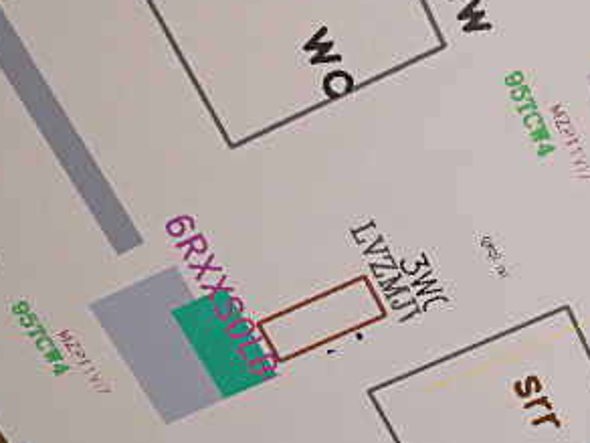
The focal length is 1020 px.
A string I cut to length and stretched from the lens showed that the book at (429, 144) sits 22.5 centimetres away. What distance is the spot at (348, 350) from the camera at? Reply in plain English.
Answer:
24.6 centimetres from the camera.
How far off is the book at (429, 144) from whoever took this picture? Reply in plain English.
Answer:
Based on your figure, 22.5 centimetres.
